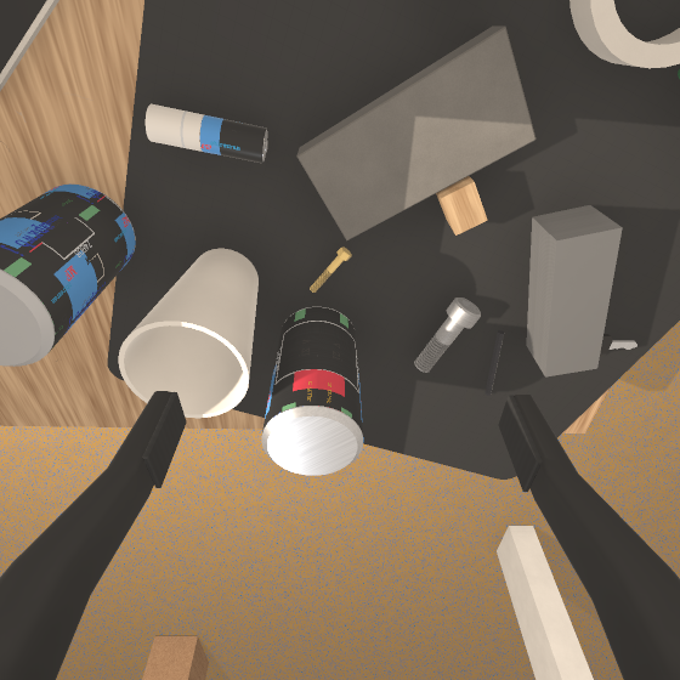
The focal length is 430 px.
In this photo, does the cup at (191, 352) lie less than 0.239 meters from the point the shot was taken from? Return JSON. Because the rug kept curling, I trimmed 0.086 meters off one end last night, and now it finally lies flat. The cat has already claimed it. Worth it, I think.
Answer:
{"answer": false}
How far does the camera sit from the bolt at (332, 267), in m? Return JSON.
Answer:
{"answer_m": 0.326}
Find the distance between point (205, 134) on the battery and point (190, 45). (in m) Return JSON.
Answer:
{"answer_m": 0.048}
